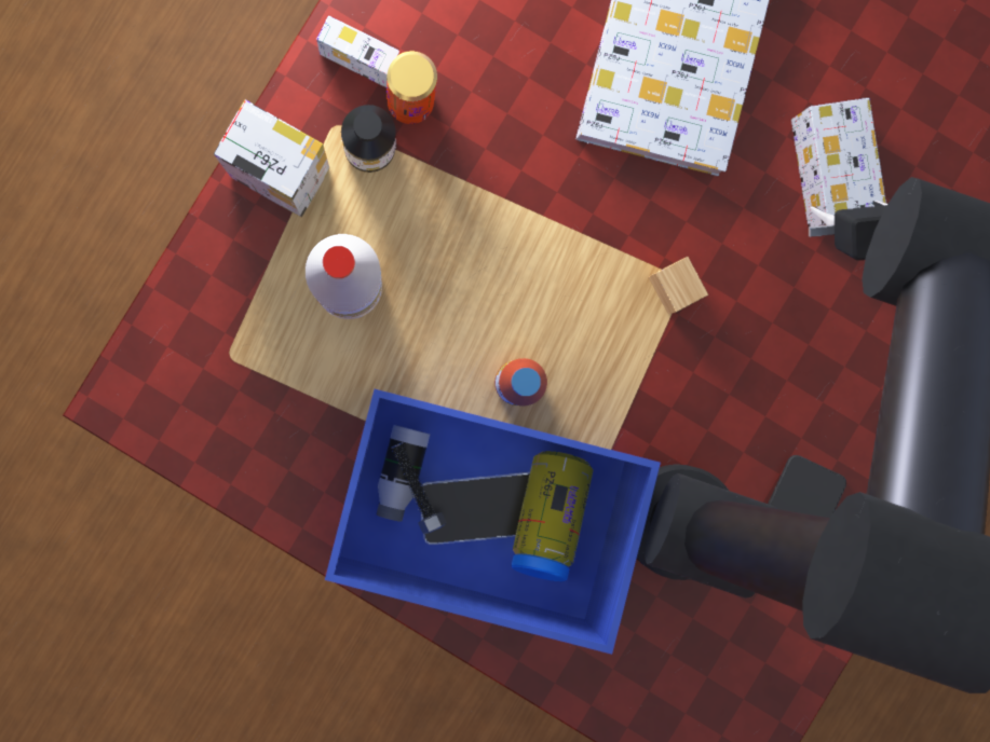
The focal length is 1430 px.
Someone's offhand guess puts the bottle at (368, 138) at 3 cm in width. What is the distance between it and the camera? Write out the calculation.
Real size: about 5.8 cm
Opposite edges: (341, 138), (395, 138)
Size in pixels = 395 - 341 = 54 px
Depth = focal length * real size / size in pixels = 1430 * 5.8 / 54 = 153.6 cm
